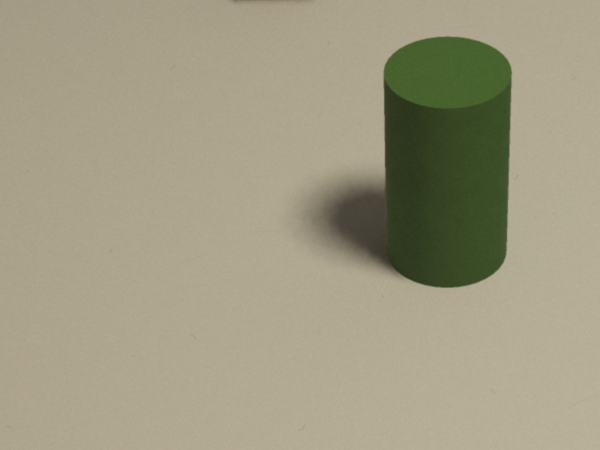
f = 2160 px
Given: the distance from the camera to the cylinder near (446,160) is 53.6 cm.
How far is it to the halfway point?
26.8 cm.

